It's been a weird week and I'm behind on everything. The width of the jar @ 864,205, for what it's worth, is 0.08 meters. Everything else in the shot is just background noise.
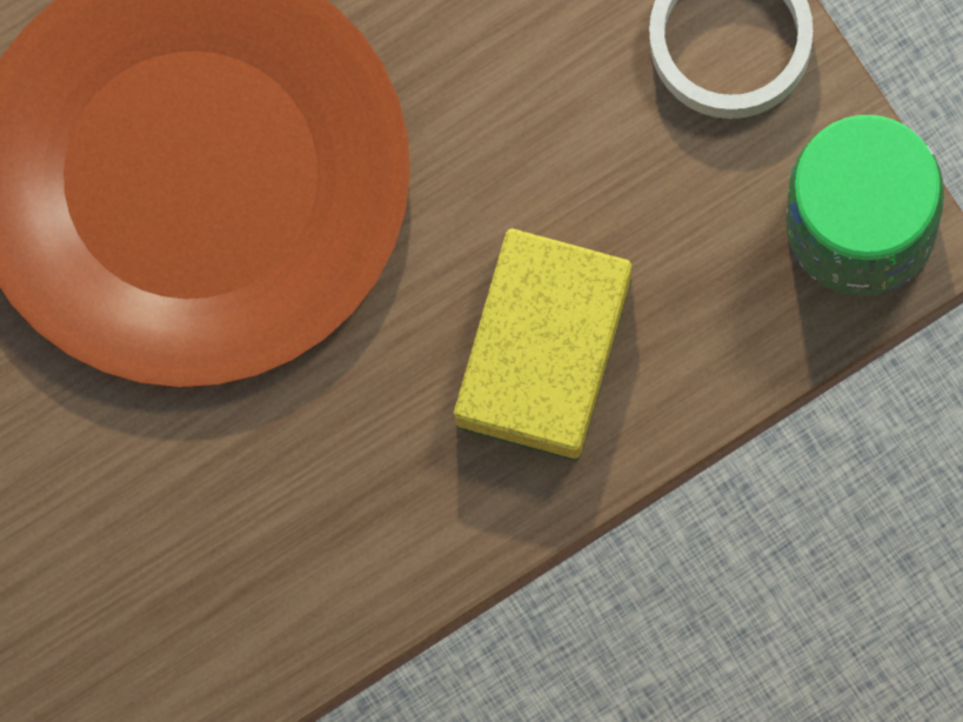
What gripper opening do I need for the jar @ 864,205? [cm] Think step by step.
Real size ≈ 8.0 cm, as given
Answer: 8.0 cm
